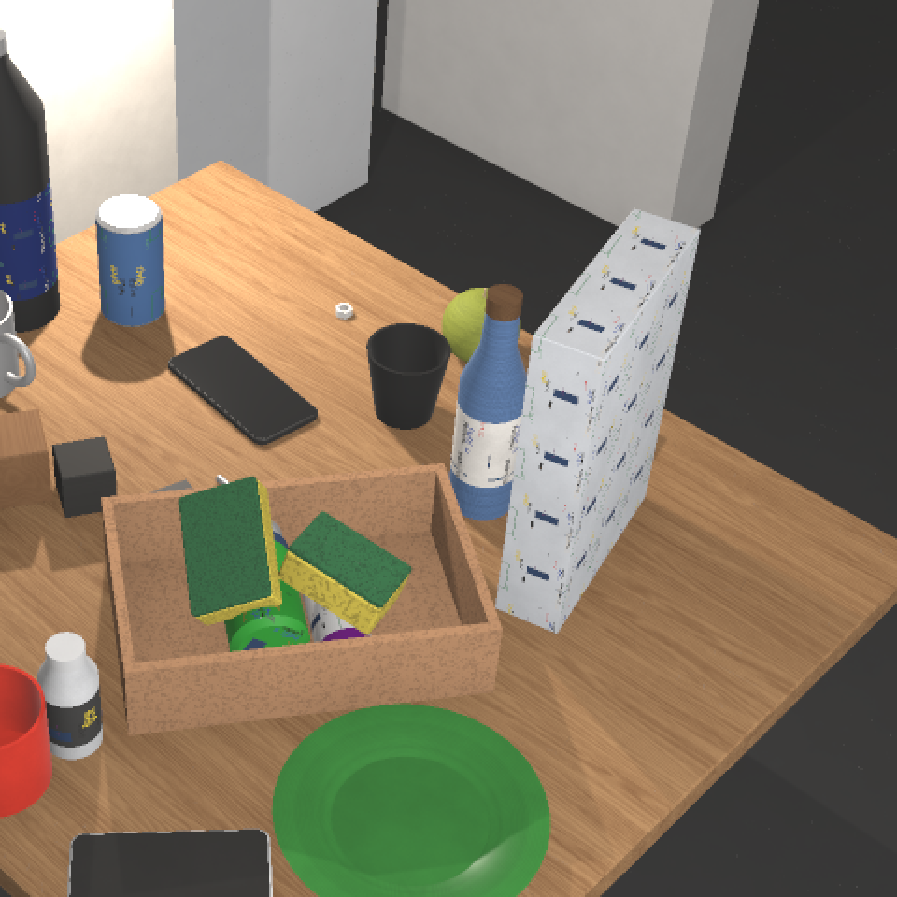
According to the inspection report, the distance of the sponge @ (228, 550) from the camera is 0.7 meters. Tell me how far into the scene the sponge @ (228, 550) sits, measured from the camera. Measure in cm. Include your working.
Distance from the camera = 70.0 cm, as given
No estimate is needed, so the answer is 70.0 cm.
